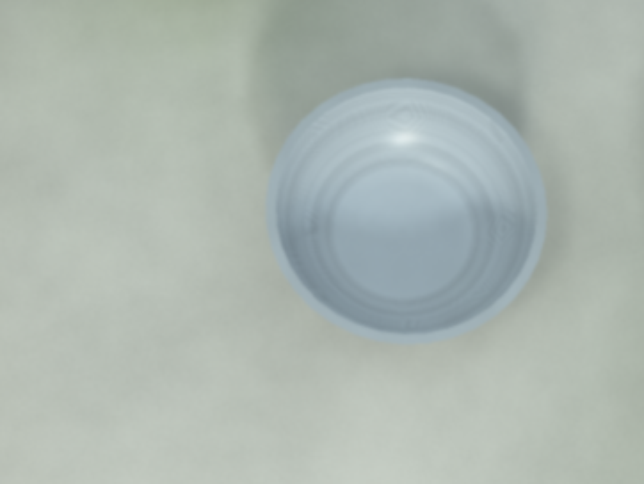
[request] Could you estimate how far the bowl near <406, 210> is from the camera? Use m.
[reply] 0.597m or so.
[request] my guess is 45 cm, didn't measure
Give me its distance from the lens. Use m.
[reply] 0.597m, roughly.
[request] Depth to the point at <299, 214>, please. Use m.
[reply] Roughly 0.588m.
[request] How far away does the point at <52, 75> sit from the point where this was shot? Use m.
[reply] I'd say 0.614m.
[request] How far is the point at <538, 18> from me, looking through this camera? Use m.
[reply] Close to 0.623m.
